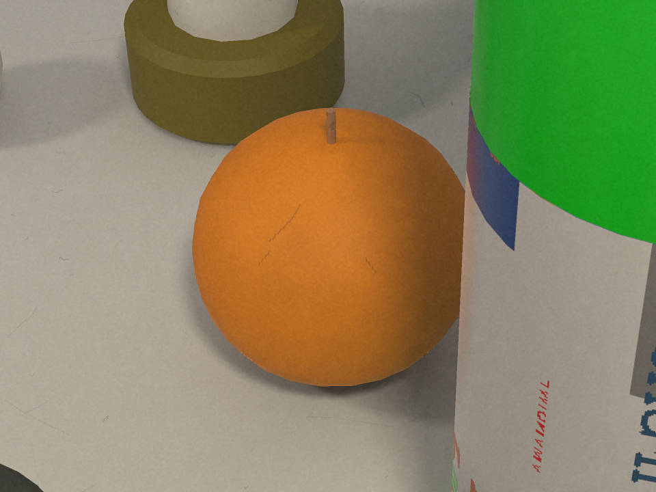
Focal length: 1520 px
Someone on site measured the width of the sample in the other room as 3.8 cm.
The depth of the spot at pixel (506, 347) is 29 cm.
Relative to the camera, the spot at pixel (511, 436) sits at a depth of 30 cm.
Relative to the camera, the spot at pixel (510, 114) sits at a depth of 26 cm.
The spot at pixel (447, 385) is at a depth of 44 cm.
